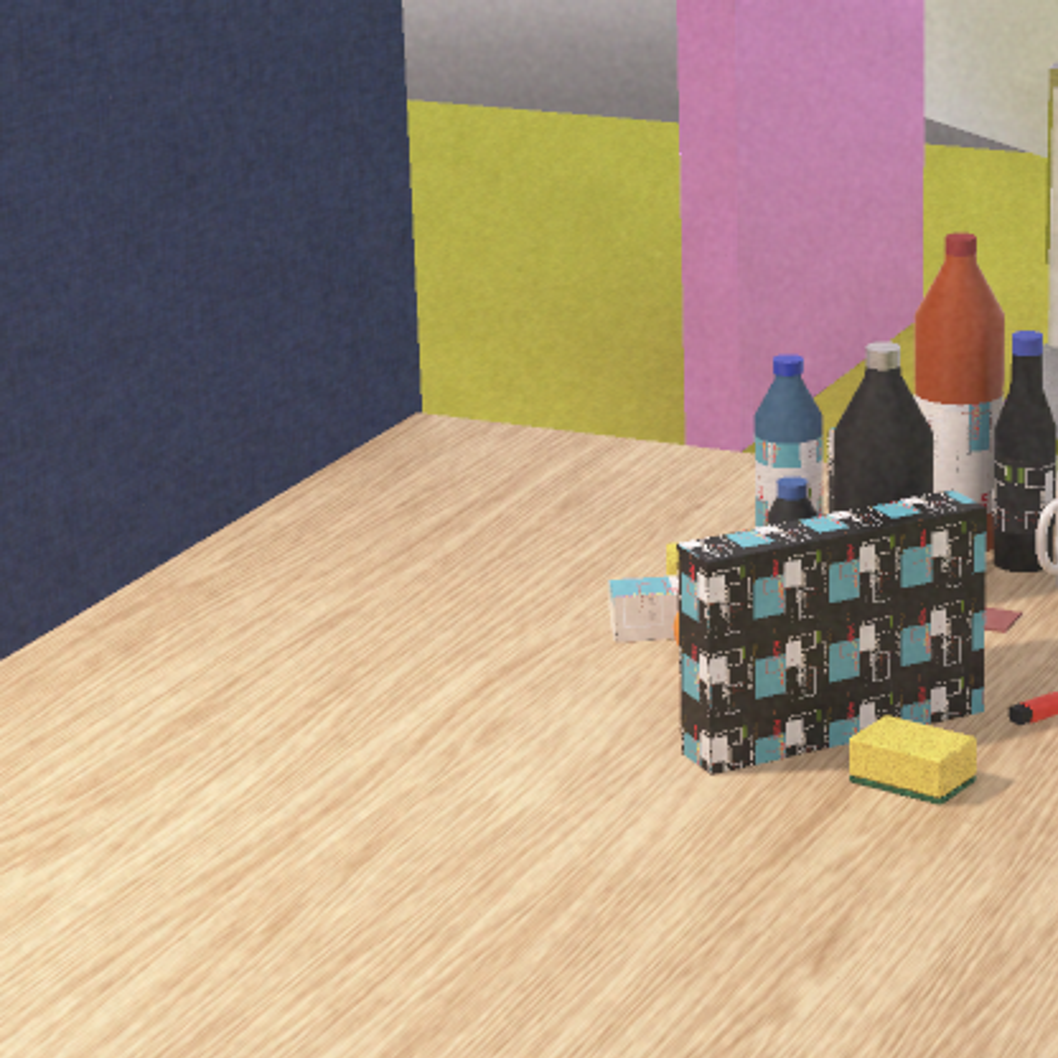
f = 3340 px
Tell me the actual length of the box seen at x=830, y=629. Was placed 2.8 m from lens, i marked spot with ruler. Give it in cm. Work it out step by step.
Depth ≈ 280.0 cm (as stated)
Opposite edges: (680, 661), (982, 602)
Apparent span = √((982 - 680)² + (661 - 602)²) = 308 px
Actual span = depth · apparent span / focal length = 280.0 · 308 / 3340 = 25.8 cm
